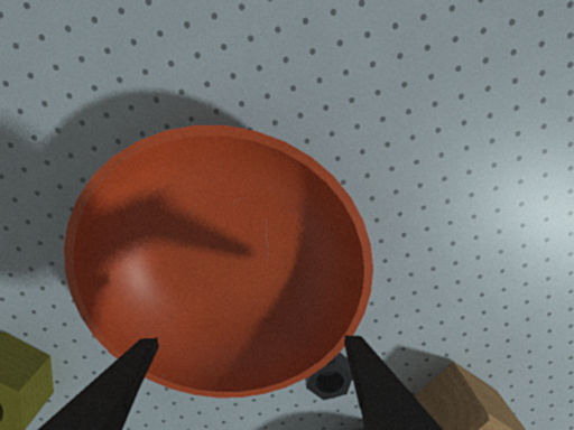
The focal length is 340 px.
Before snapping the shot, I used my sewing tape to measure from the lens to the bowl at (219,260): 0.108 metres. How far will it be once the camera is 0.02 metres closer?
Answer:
0.088 metres
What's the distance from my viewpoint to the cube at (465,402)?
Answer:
around 0.113 metres
